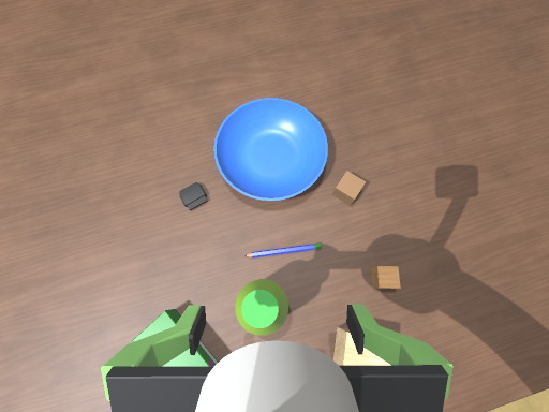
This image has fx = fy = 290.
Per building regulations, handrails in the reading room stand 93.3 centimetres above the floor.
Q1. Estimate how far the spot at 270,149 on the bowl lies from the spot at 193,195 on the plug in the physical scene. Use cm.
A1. 12.4

